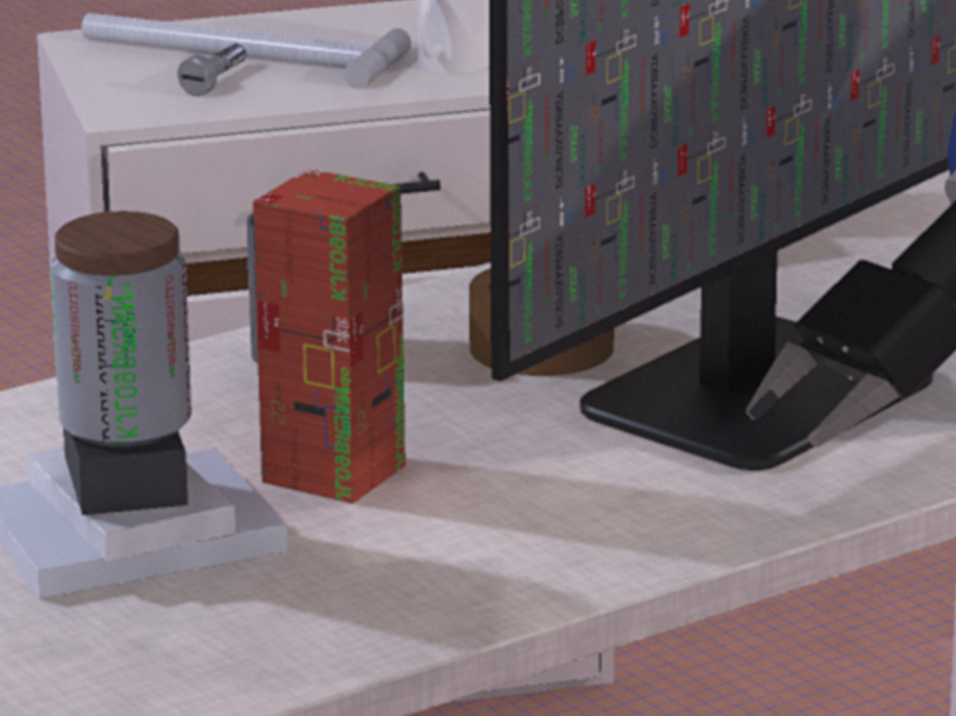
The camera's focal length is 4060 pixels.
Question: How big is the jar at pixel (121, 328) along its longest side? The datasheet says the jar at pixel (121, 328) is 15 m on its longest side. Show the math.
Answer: 15 m can't be right, so I'll go by the picture.
Depth ≈ 259.4 cm
Edges: (115, 211), (128, 444)
Size in pixels = √((128 − 115)² + (444 − 211)²) = 233 px
Real size = depth × size in pixels ÷ focal length = 259.4 × 233 ÷ 4060 = 14.9 cm
